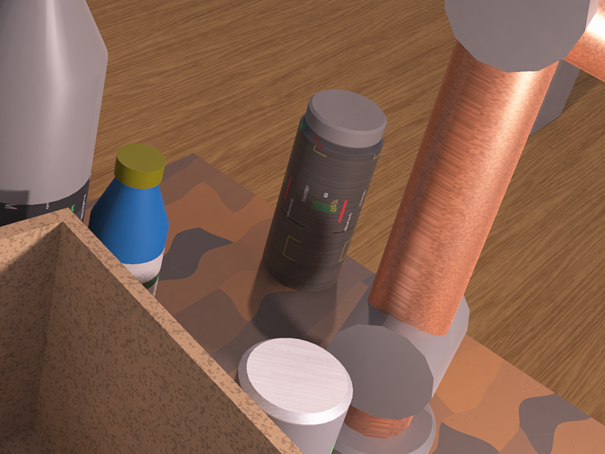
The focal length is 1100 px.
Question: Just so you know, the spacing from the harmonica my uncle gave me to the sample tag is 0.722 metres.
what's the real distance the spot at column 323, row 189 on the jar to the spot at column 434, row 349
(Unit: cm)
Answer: approx 18.7 centimetres

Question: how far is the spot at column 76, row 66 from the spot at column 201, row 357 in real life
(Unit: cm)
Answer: They're about 17.3 centimetres apart.

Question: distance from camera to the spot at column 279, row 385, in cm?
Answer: Close to 60 centimetres.

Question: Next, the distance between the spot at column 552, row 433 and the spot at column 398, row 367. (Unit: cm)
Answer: Around 20.7 centimetres, point to point.

